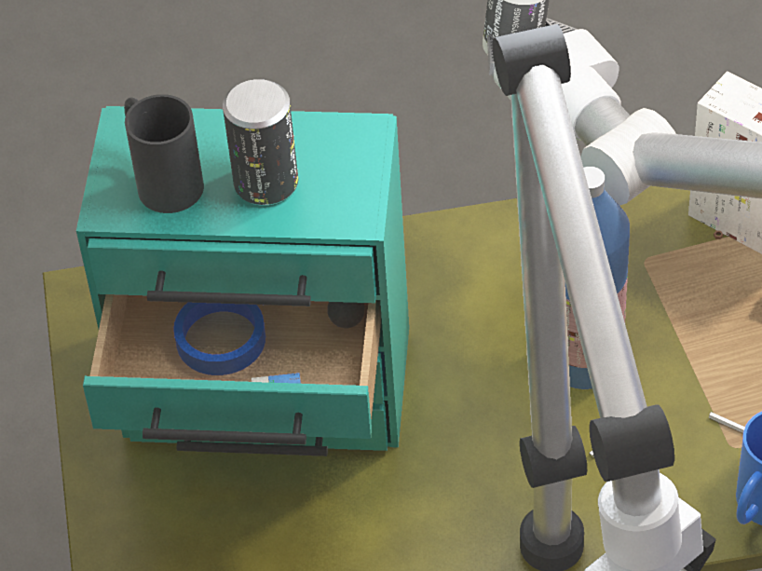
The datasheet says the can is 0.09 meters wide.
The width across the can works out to 0.09 meters.
